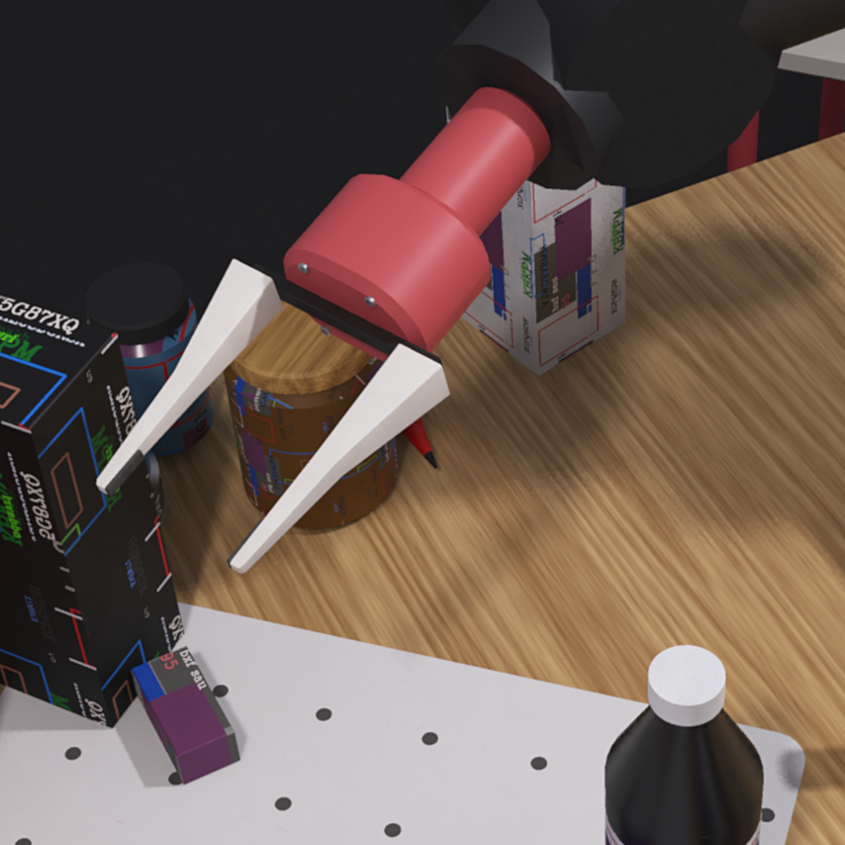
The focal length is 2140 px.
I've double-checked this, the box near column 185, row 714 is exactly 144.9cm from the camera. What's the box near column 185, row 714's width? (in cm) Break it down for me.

Depth = 144.9 cm (from the question)
Edges: (155, 730), (215, 698)
Span in the image = √((215 - 155)² + (730 - 698)²) = 68 px
True span = depth · span in the image / focal length = 144.9 · 68 / 2140 = 4.6 cm
